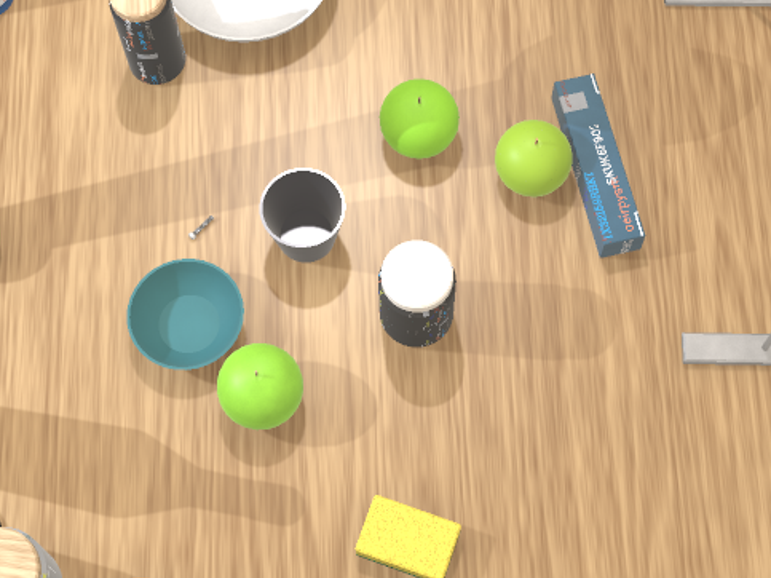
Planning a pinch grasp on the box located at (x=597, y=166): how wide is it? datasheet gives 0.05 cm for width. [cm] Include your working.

0.05 cm can't be right, so I'll go by the picture.
Depth ~ 168.2 cm
Endpoints: (575, 172), (619, 158)
Size in pixels = sqrt((619 - 575)**2 + (172 - 158)**2) = 46 px
Focal length ~ 1650 px
Physical size = depth * size in pixels / focal length = 168.2 * 46 / 1650 = 4.7 cm
